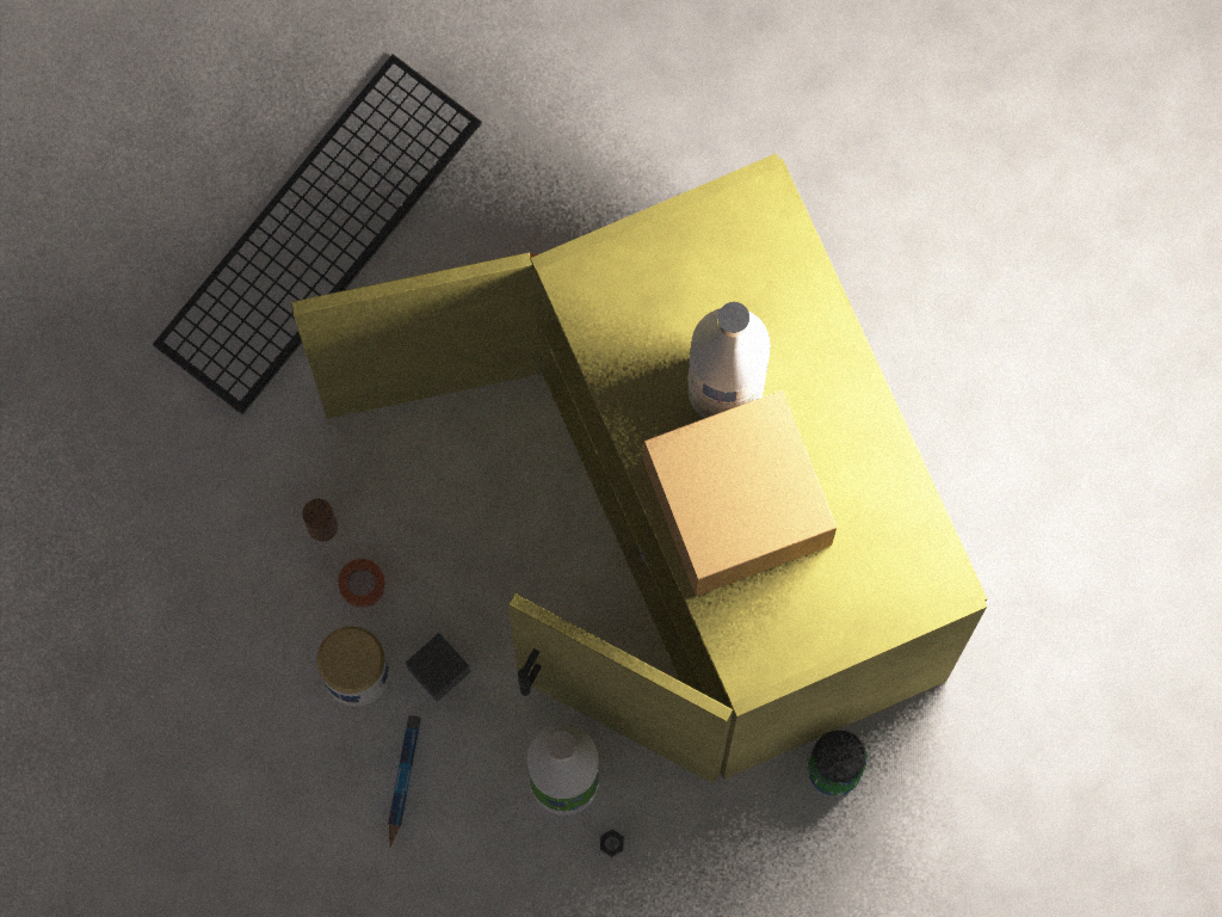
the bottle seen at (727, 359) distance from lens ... 3.9m.
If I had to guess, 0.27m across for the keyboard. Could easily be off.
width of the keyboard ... 0.13m.
